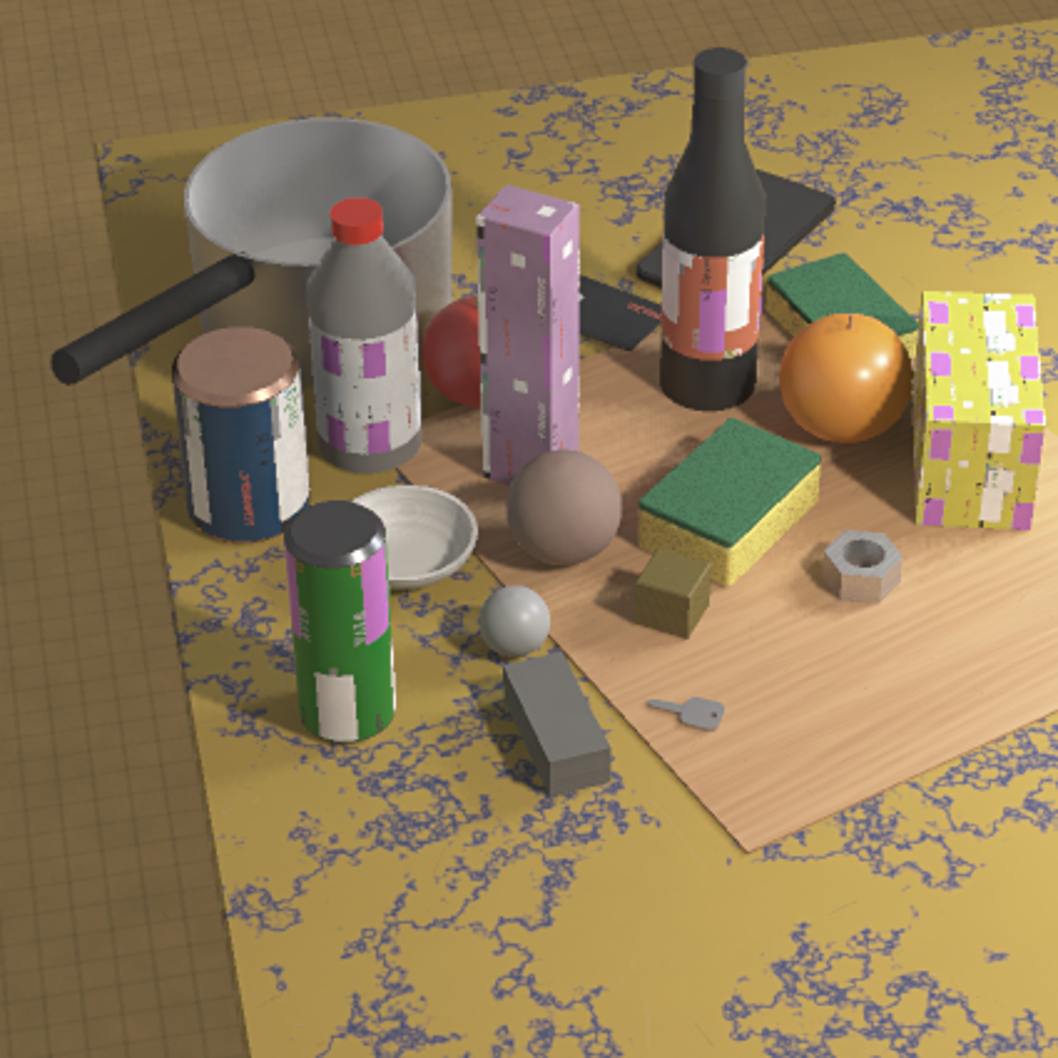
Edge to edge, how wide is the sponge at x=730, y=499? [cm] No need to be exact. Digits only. 7
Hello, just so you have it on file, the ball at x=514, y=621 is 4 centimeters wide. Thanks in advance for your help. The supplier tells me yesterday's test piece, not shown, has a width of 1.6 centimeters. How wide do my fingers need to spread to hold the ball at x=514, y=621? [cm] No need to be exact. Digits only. 4
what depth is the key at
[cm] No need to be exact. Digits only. 155
